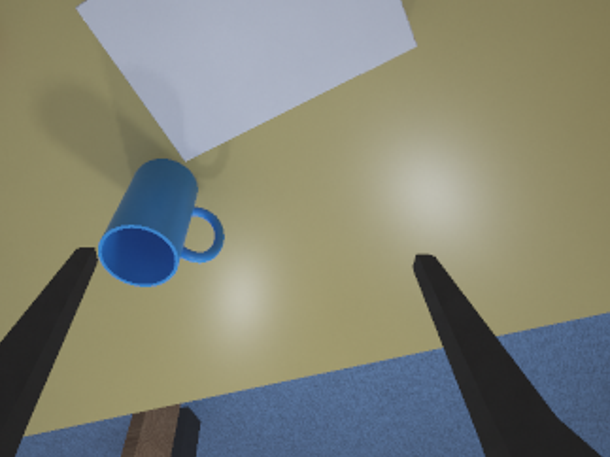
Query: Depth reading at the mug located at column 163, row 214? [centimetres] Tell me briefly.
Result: The mug located at column 163, row 214 sits about 37.4 centimeters away.
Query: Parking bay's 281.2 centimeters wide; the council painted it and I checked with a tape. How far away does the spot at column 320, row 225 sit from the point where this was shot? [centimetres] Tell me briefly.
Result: Its depth is about 50.4 centimeters.
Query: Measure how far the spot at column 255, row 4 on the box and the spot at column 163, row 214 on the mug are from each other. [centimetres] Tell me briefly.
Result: roughly 18.6 centimeters
